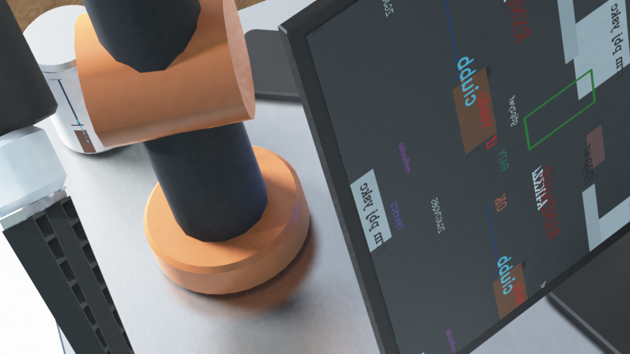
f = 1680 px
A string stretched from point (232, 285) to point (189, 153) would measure 13 centimeters.
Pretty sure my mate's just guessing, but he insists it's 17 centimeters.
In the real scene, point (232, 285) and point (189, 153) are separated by 13 centimeters, point to point.
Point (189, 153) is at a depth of 120 centimeters.
